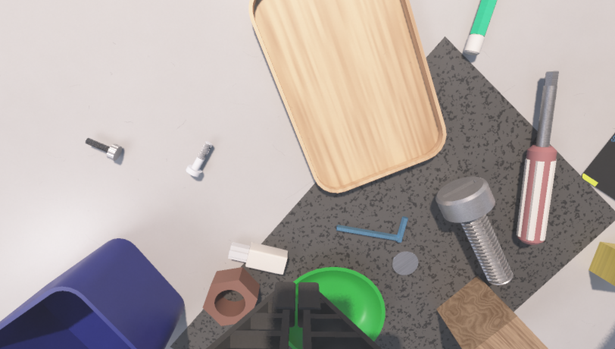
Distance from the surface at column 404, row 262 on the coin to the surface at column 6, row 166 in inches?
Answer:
13 in.
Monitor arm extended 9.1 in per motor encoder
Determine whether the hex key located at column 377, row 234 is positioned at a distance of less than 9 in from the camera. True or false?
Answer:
False.
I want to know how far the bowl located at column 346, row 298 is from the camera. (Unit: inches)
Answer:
11 in.
